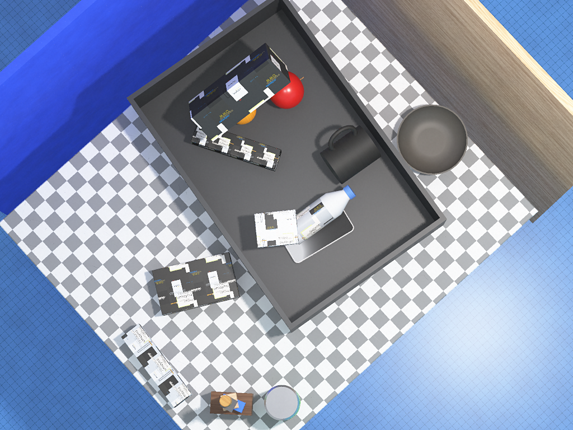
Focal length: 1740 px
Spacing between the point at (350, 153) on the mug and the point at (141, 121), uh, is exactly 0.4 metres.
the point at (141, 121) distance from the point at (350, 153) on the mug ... 0.4 metres
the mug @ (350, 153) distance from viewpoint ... 3.1 metres
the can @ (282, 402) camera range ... 3.1 metres
